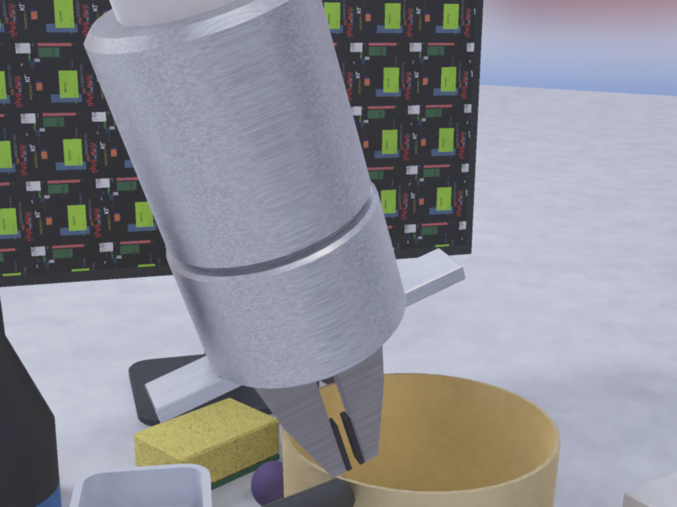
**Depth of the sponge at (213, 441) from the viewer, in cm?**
approx. 80.9 cm

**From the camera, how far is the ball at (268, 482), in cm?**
approx. 75.9 cm

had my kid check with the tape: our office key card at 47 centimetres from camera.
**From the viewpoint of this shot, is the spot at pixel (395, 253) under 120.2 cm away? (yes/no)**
yes

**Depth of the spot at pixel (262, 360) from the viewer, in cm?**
approx. 27.8 cm

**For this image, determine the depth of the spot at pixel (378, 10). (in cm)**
approx. 96.9 cm

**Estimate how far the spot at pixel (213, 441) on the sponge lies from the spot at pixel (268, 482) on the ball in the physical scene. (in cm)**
approx. 7.6 cm

